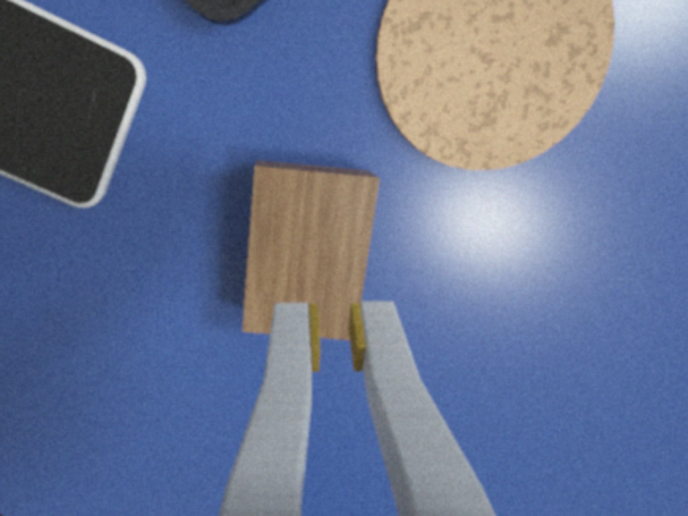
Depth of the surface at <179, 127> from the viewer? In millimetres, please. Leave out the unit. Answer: 216
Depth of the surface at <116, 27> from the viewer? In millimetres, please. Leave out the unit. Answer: 201
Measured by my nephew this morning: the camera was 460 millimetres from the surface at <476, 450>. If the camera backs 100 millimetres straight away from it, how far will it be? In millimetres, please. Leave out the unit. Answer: 560
